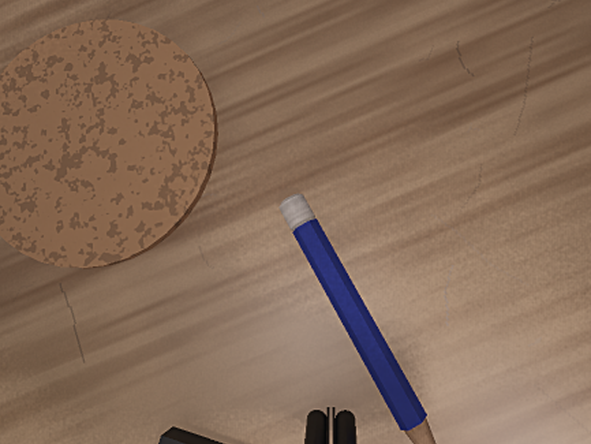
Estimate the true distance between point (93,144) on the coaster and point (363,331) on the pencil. roughly 12 cm
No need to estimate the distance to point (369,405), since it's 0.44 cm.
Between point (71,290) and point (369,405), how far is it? roughly 11.4 cm
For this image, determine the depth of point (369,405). 0.44 cm can't be right. It looks like about 14.8 cm.
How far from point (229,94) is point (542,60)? roughly 11.5 cm
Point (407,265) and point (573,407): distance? roughly 6.8 cm
